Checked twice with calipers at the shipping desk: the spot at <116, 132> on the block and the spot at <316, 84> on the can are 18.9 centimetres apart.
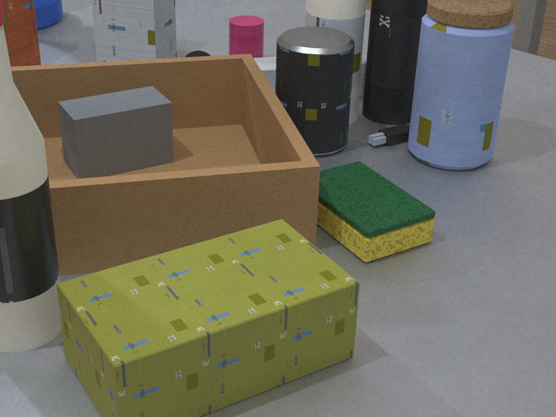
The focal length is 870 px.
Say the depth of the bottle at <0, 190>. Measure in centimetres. 51.6 cm
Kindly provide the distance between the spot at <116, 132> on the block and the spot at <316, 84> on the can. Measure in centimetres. 18.9 cm
